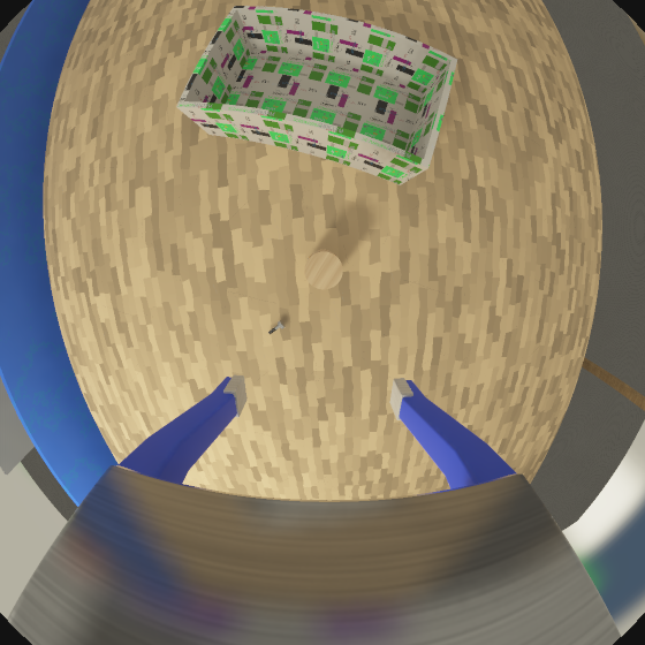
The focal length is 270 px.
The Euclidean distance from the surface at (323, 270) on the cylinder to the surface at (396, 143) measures 16.4 centimetres.
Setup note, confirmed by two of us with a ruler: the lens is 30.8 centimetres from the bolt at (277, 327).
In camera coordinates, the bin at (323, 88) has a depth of 22.5 centimetres.
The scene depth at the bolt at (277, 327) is 30.8 centimetres.
